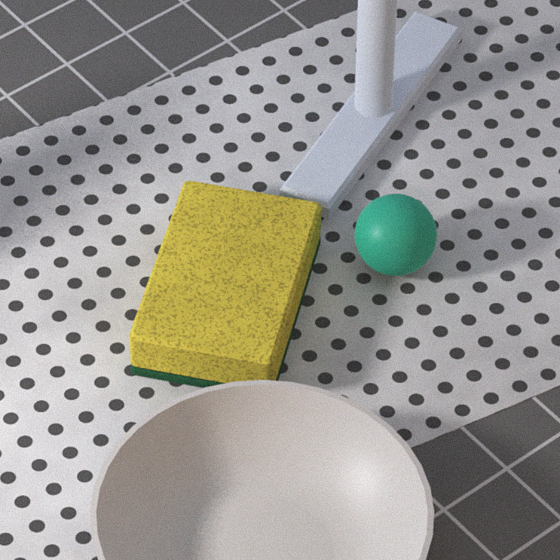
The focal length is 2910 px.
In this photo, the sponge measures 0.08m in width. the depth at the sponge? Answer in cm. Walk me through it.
Physical size = 8.0 cm (given)
Edges: (154, 266), (299, 311)
Apparent size = √((299 - 154)² + (311 - 266)²) = 152 px
Depth = focal length × physical size / apparent size = 2910 × 8.0 / 152 = 153.2 cm
